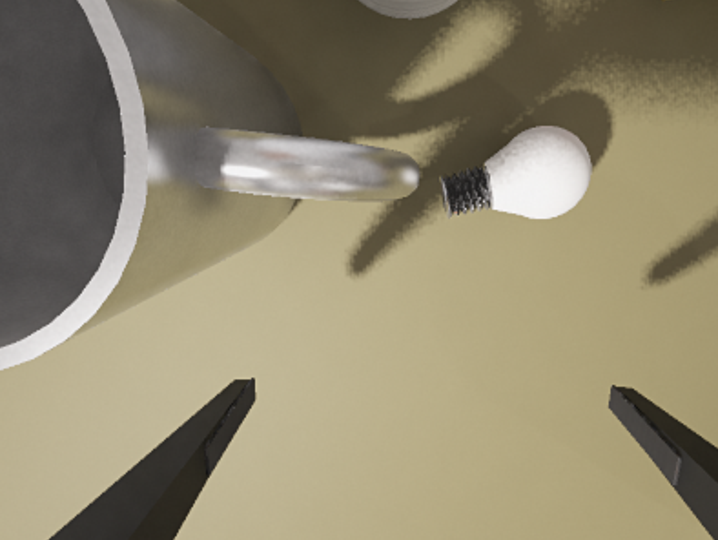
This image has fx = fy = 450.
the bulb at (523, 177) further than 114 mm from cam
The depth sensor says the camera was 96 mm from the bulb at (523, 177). No.
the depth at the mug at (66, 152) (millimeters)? 112 mm.
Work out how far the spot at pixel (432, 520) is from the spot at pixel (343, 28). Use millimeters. 144 mm.
